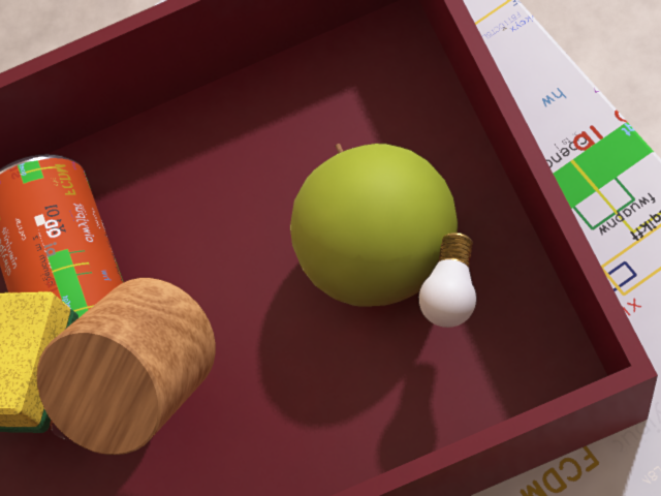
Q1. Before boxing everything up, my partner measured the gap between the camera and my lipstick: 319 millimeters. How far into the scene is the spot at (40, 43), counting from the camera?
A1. ~1811 millimeters

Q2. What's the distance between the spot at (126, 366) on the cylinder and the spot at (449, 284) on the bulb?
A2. ~141 millimeters

